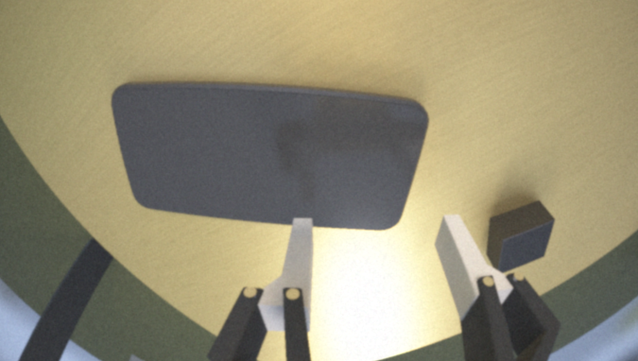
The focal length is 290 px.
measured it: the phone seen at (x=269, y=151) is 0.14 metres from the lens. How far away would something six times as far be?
It works out to 0.84 metres.
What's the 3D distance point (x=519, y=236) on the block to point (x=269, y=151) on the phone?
0.16 metres
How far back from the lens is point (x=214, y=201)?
It's 0.158 metres away.
